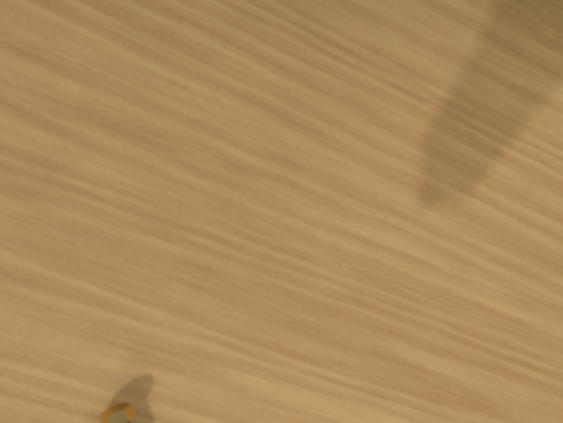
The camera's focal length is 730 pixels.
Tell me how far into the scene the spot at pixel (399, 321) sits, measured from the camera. roughly 0.215 m
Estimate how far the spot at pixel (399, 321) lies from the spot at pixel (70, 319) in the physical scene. roughly 0.094 m
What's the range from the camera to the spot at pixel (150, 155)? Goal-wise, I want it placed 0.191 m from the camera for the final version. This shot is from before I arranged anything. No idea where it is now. roughly 0.195 m
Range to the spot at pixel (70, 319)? roughly 0.191 m
